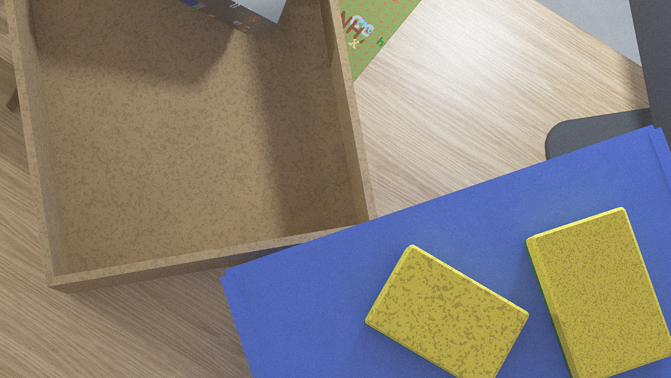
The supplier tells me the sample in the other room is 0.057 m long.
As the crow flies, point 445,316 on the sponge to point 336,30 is 0.44 m.
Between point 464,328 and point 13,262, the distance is 0.6 m.
